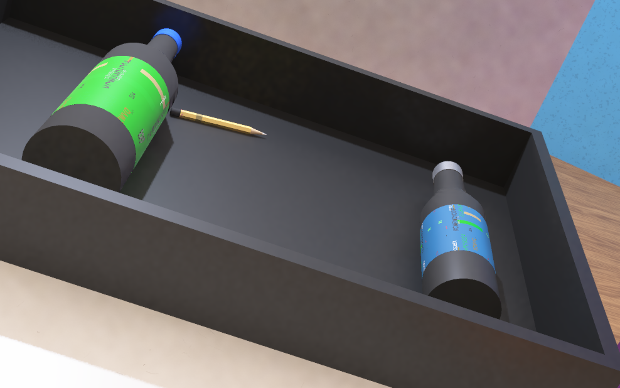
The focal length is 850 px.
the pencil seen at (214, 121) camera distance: 849 mm
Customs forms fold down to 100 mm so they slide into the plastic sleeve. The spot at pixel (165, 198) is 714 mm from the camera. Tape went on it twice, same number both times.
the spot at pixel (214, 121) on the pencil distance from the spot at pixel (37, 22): 236 mm
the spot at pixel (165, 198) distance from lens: 714 mm
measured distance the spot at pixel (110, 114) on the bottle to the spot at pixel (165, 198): 97 mm
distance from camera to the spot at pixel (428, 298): 582 mm
